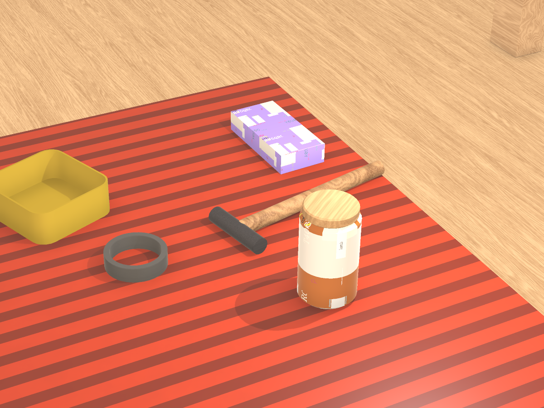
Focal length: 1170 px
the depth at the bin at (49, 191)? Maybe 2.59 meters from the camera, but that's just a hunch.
1.87 meters.

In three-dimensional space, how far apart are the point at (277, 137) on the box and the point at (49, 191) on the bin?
0.39 meters.

